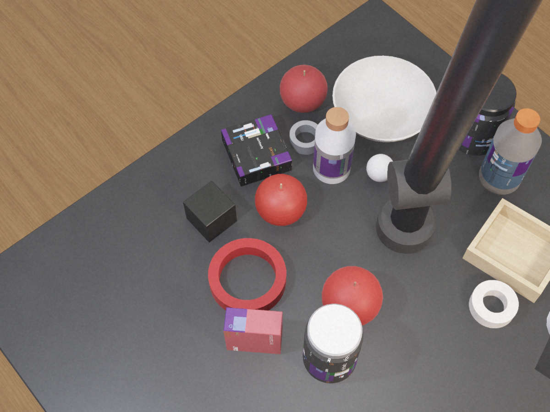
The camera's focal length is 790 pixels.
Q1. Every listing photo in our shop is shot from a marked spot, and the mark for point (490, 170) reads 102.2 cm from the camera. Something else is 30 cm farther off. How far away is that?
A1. 132.2 cm

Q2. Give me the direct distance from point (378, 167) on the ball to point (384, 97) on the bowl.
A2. approximately 14 cm

